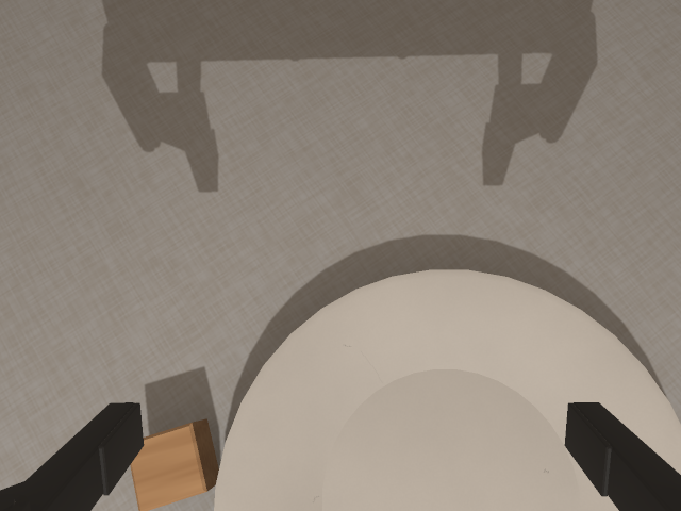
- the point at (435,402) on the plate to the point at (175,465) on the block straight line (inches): 4.2
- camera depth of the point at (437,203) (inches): 9.7
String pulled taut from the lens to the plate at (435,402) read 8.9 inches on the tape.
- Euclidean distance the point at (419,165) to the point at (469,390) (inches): 4.3
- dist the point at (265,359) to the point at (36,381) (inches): 4
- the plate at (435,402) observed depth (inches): 8.9
